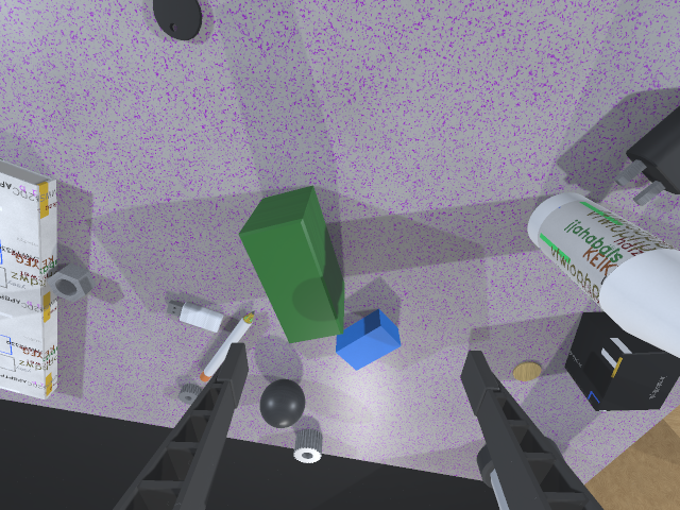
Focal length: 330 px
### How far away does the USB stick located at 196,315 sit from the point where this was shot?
28.2 cm

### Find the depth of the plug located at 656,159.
19.3 cm

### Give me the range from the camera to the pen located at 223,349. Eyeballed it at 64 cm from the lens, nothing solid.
29.9 cm

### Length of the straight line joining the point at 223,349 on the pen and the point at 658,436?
112.1 cm

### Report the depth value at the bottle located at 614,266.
16.4 cm

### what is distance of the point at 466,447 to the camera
37.8 cm

